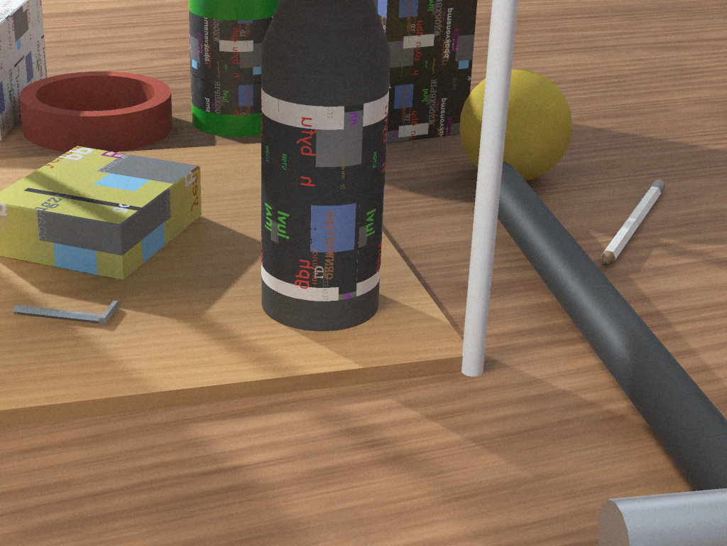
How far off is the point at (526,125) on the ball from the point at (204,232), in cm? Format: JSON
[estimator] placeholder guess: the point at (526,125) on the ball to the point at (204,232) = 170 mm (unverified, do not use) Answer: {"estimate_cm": 19.5}
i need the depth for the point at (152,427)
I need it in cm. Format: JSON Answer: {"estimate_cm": 45.5}
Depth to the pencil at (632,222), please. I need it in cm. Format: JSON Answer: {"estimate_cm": 63.7}
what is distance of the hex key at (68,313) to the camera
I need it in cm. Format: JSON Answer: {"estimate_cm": 51.3}
